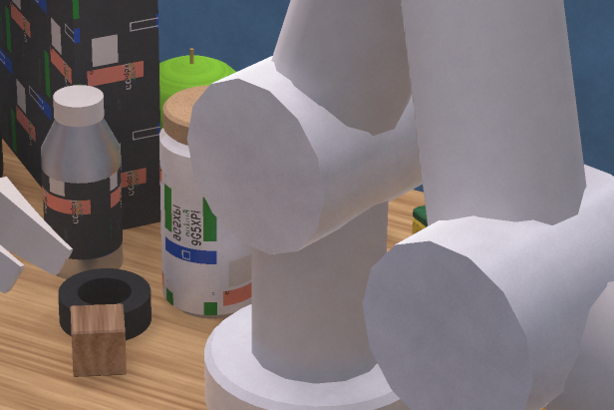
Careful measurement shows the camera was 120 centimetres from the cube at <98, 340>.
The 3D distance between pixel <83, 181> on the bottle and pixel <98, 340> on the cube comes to 10.7 centimetres.
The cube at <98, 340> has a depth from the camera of 120 centimetres.
